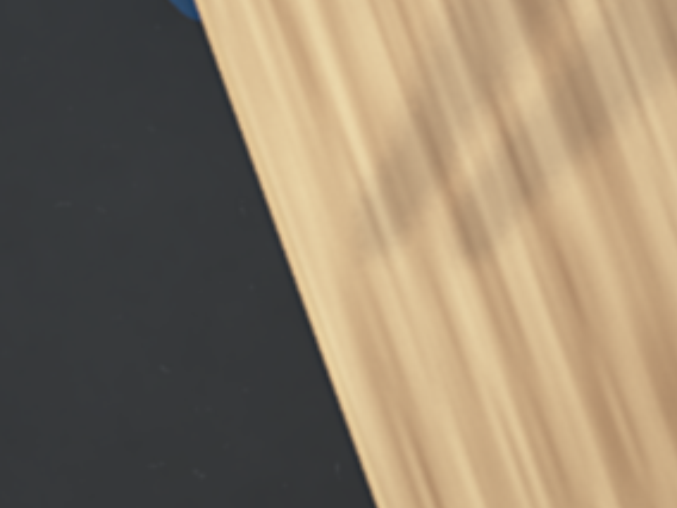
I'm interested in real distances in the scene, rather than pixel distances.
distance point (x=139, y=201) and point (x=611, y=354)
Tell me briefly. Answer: ~86.8 centimeters
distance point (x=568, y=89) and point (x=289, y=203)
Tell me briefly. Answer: It comes to 5.2 centimeters.
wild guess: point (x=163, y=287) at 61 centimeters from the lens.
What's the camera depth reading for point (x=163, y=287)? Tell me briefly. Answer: Maybe 103.4 centimeters.
